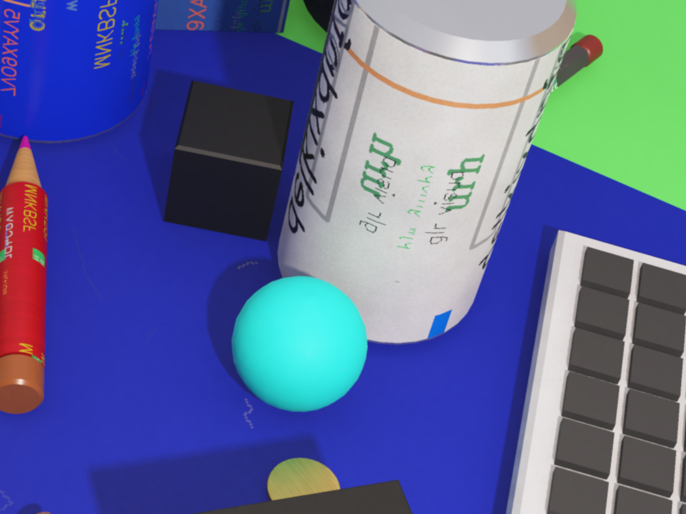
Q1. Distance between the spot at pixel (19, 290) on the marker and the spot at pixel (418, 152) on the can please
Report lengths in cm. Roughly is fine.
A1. 13

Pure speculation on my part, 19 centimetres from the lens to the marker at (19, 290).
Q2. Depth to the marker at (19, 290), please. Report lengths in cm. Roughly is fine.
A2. 47

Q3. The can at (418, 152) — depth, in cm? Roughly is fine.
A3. 44

